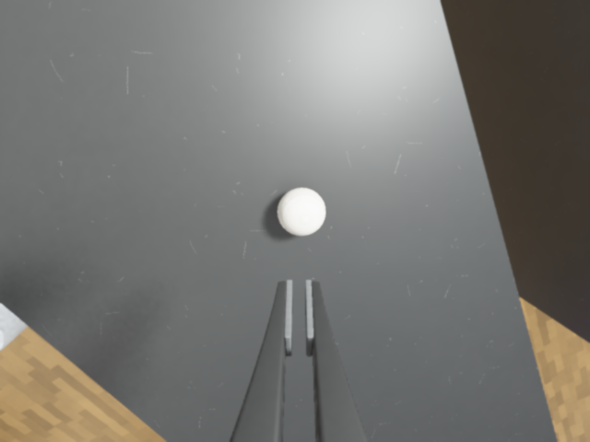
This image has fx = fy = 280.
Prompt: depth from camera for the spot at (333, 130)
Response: 33.5 centimetres.

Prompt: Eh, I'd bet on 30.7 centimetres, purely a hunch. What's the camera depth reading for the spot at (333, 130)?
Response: 33.5 centimetres.

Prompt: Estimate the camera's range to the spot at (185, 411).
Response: 45.1 centimetres.

